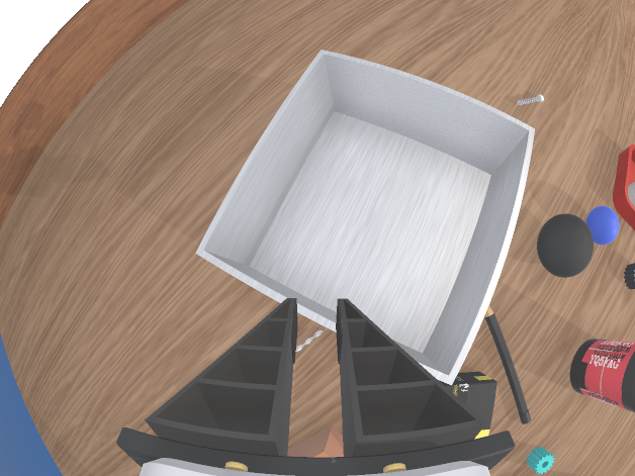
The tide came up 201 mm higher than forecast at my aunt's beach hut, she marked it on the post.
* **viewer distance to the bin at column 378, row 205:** 258 mm.
